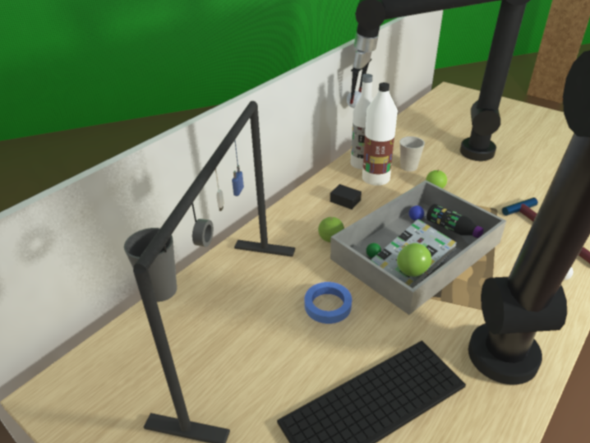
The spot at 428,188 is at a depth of 146.3 centimeters.
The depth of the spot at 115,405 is 100.3 centimeters.
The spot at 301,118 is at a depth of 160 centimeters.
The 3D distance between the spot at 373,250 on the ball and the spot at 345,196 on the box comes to 25.2 centimeters.
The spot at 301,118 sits 160 centimeters from the camera.
